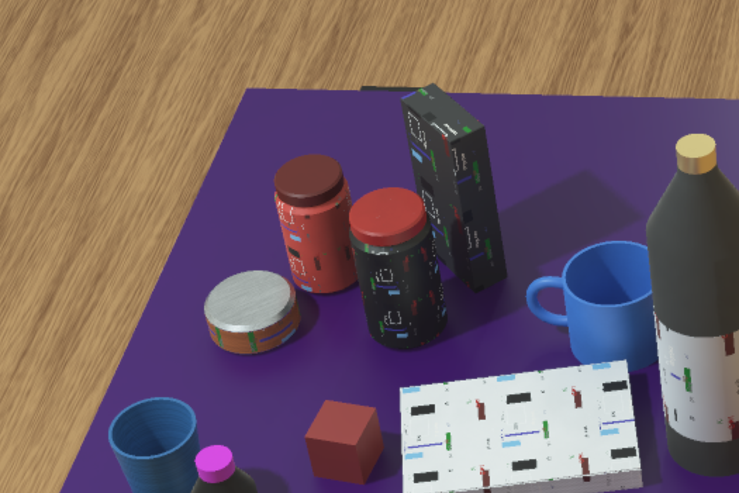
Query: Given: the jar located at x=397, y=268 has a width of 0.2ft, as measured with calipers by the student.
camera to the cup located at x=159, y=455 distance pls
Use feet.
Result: approximately 5.8ft
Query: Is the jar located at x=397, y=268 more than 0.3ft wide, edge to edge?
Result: nope
